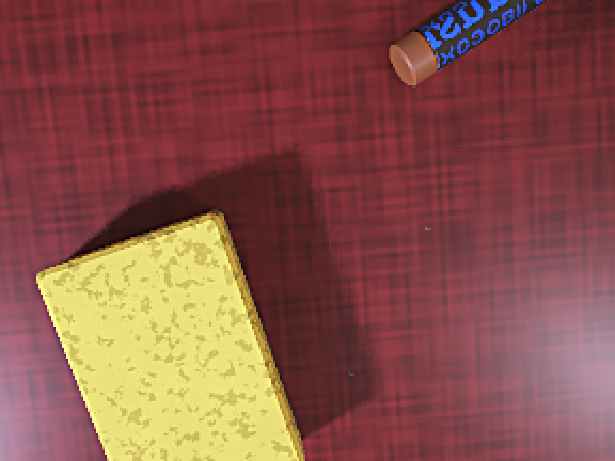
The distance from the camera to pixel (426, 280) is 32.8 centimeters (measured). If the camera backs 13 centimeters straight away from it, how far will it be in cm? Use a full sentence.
That comes to 45.8 centimeters.

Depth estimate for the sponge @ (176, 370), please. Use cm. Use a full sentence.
The distance from the camera to the sponge @ (176, 370) is 27.6 centimeters.

